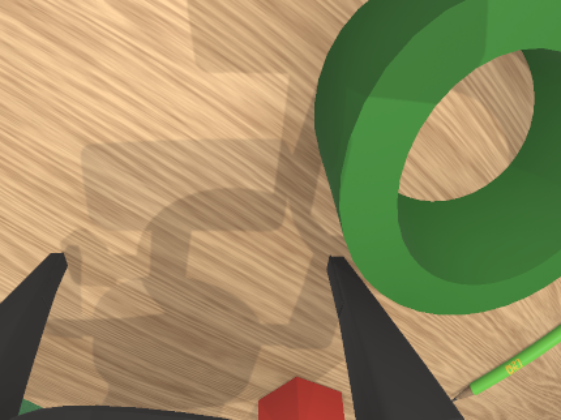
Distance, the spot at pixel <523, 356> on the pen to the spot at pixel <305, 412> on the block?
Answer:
About 159 mm.
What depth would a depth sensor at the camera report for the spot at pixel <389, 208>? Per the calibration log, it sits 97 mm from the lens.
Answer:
97 mm.
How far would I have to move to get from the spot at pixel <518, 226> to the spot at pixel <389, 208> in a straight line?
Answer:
About 69 mm.
